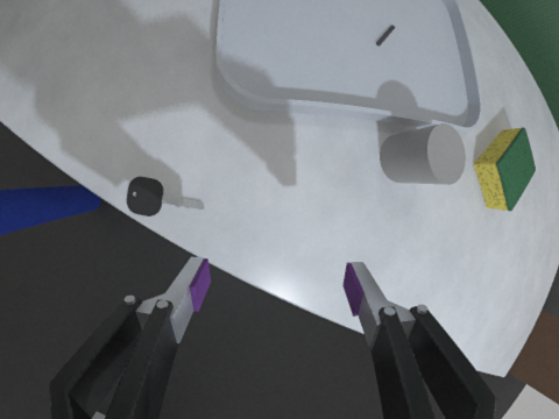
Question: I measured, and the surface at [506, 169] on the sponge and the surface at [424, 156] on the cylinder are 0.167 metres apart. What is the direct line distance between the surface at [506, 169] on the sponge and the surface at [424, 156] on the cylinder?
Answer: 0.167 metres

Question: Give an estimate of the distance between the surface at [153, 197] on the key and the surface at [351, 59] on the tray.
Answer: 0.214 metres

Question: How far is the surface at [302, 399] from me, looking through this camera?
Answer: 1.105 metres

